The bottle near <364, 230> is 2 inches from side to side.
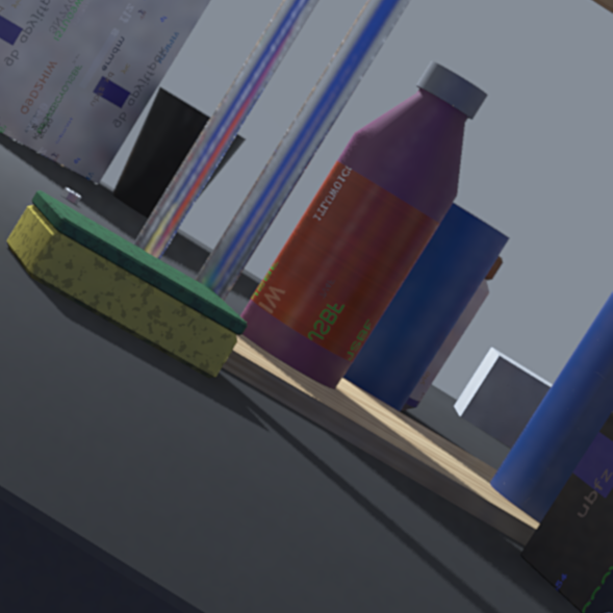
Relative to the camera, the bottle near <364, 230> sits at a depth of 36 inches.
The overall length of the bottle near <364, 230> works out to 6 inches.
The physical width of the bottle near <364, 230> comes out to 2 inches.
